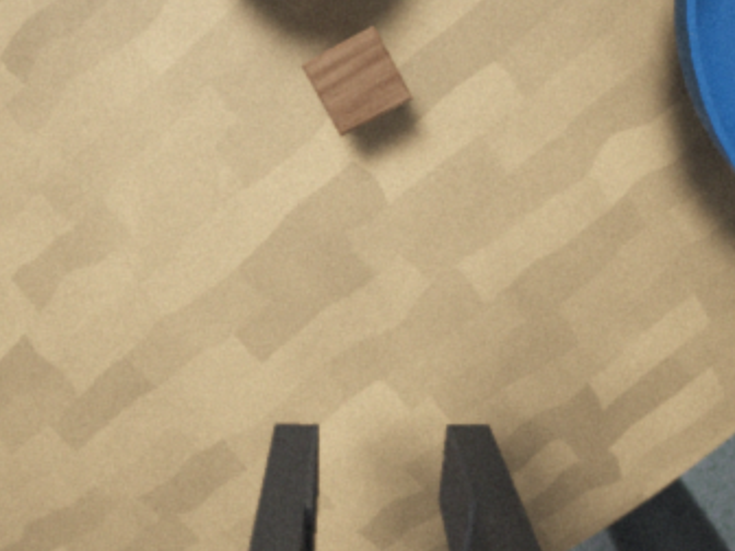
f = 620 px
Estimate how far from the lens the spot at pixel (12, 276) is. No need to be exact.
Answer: 22 cm.
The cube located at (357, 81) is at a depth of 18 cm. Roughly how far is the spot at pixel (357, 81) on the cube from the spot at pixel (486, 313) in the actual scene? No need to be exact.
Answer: 10 cm.
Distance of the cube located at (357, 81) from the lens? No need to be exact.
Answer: 18 cm.
